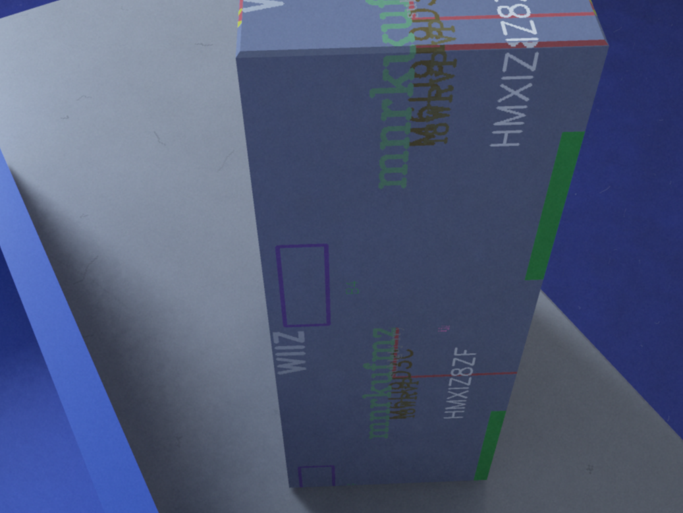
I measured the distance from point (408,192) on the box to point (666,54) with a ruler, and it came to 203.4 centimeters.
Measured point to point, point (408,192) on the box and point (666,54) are 203.4 centimeters apart.
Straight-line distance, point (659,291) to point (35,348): 140.7 centimeters.
